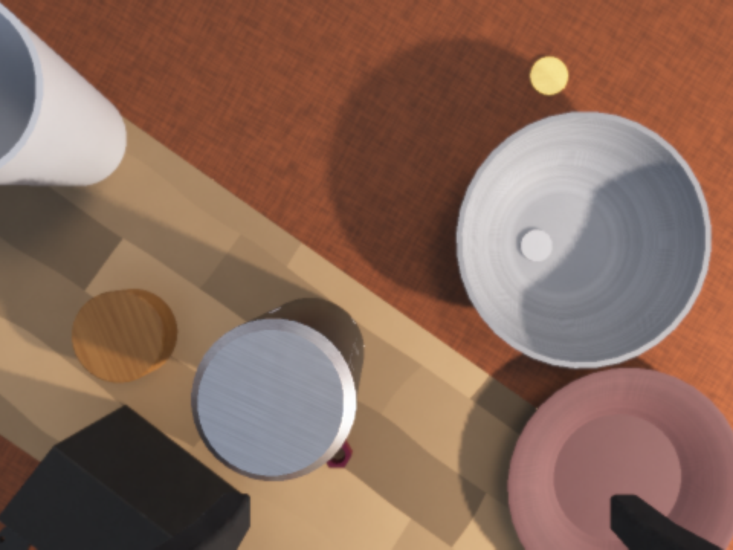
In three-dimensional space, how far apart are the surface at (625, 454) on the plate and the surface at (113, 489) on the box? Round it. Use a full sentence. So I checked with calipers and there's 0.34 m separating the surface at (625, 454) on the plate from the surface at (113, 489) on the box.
Going straight from the surface at (625, 454) on the plate to the surface at (113, 489) on the box covers 0.34 m.
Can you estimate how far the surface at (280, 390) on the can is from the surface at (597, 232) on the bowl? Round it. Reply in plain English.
Straight-line distance, the surface at (597, 232) on the bowl to the surface at (280, 390) on the can: 0.26 m.
